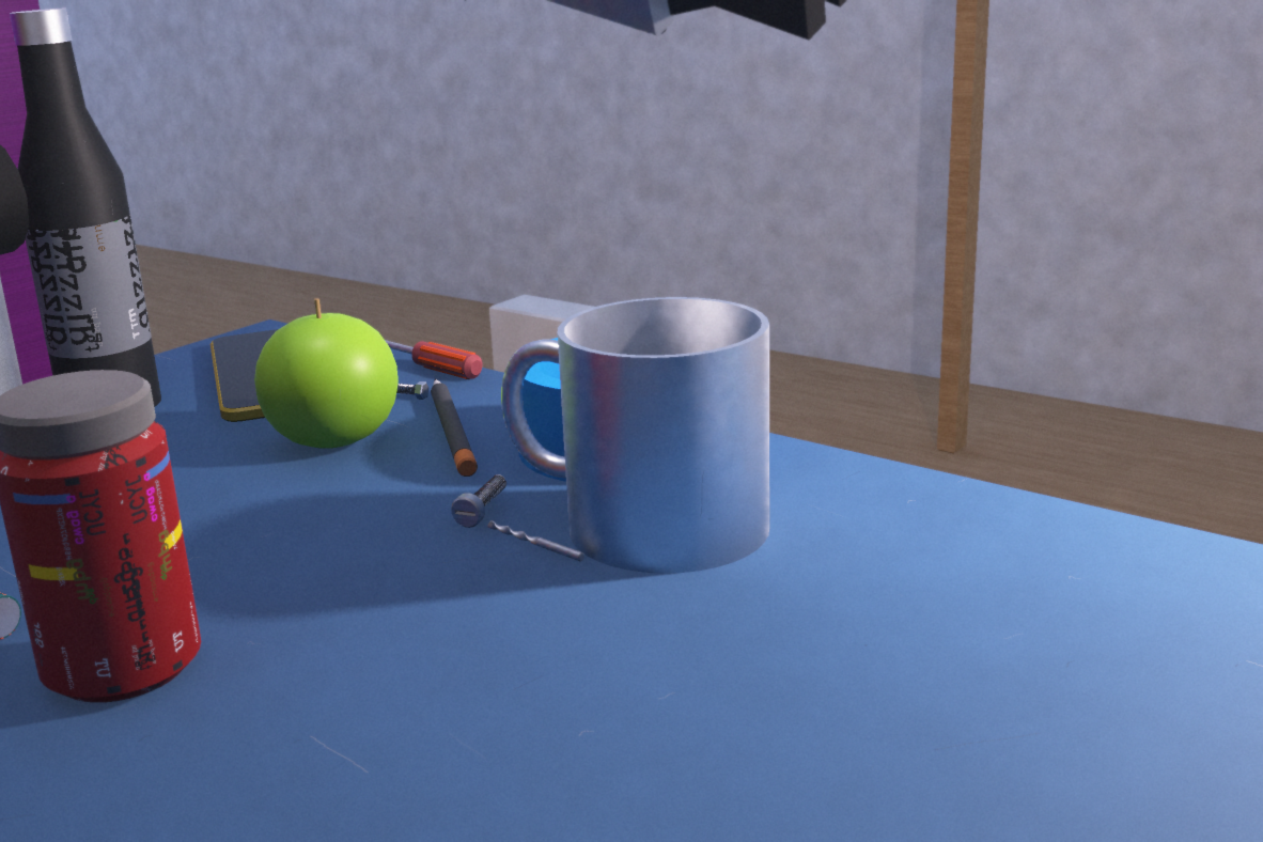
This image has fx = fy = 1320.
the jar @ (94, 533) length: 11.9cm
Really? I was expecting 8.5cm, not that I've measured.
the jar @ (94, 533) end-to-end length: 11.9cm
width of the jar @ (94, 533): 5.8cm
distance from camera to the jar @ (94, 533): 45.7cm
